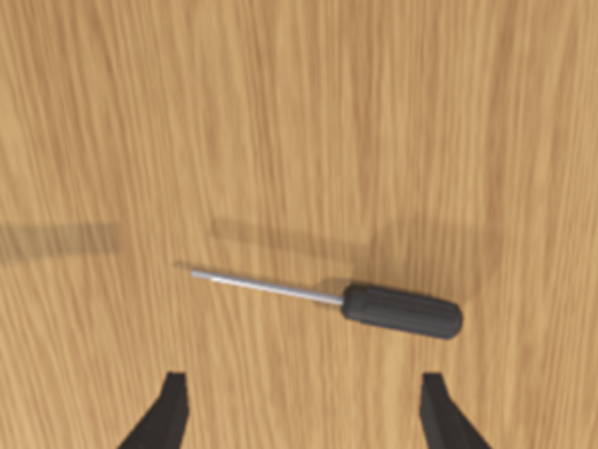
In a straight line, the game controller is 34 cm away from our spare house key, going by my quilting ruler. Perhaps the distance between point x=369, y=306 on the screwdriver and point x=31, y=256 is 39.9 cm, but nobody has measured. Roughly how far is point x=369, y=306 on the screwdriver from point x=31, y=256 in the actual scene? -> 16.5 cm
